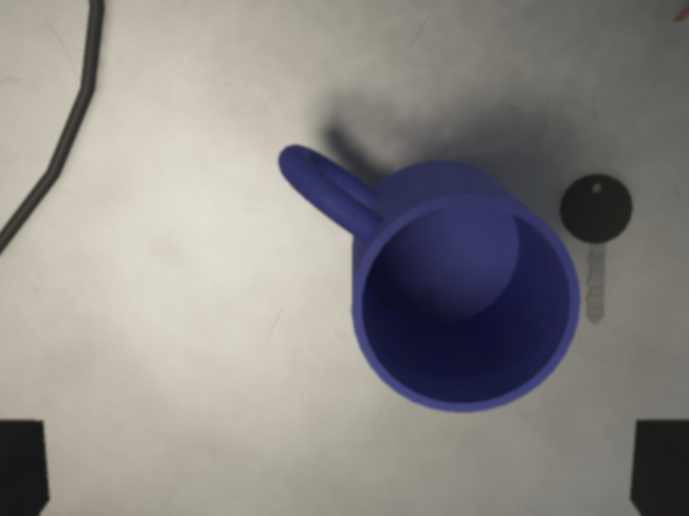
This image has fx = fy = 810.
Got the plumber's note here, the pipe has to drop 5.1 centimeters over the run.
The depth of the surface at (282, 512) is 34.5 centimeters.
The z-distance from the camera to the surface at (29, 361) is 33 centimeters.
